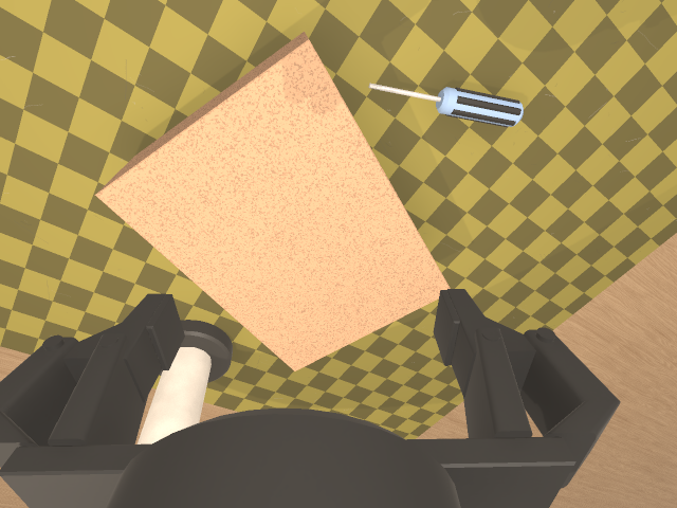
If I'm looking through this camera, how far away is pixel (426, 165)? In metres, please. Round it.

That's 0.34 m.

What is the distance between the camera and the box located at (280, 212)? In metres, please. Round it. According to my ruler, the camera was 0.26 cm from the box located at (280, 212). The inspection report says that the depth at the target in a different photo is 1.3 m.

That 0.26 cm doesn't fit this picture. I'd estimate 0.26 m.

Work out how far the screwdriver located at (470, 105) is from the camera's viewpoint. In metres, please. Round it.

Roughly 0.29 m.

